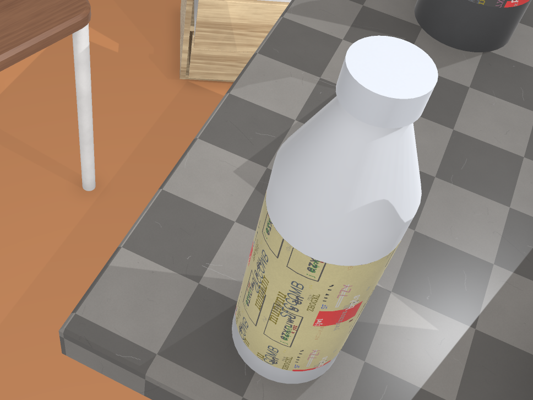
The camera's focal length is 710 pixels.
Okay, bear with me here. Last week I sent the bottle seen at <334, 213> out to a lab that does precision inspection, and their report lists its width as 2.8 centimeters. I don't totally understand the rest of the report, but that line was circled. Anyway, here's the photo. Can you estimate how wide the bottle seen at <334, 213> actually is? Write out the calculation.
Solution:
Actual size = 2.8 cm (from the question)
So the width is 2.8 cm.
